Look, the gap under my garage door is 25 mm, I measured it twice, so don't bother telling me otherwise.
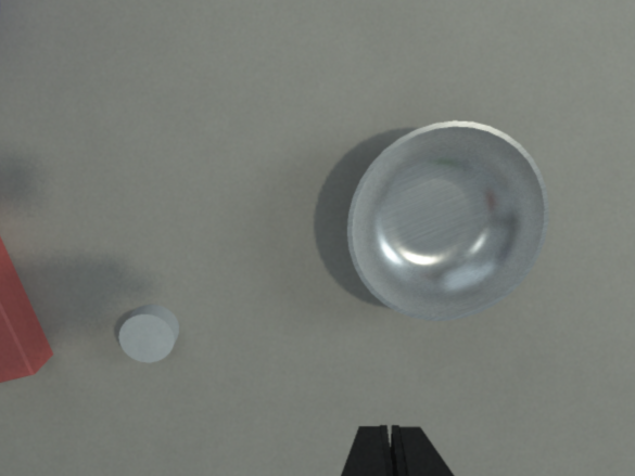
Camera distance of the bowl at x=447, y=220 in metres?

0.322

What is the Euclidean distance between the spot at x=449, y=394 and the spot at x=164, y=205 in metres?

0.256

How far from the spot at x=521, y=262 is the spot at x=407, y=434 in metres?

0.254

